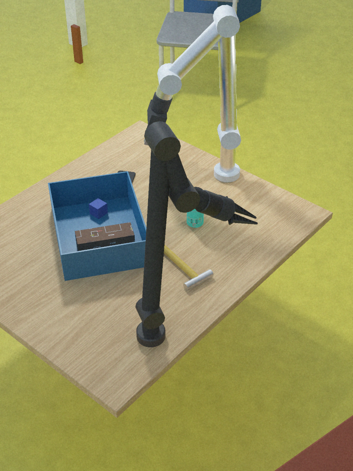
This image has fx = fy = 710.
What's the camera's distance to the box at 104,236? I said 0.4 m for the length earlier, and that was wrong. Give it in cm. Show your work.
Physical span ~ 20.1 cm
Endpoints: (75, 241), (133, 231)
Span in pixels = sqrt((133 - 75)**2 + (241 - 231)**2) = 59 px
Depth = focal length * physical span / span in pixels = 710 * 20.1 / 59 = 241.9 cm
